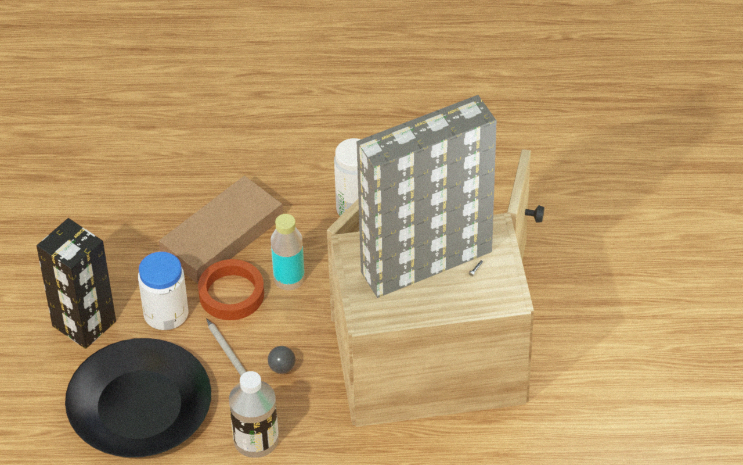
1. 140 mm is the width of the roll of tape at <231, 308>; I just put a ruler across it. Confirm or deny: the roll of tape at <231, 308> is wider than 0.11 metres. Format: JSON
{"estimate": true}
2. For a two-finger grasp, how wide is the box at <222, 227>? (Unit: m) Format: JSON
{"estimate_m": 0.13}
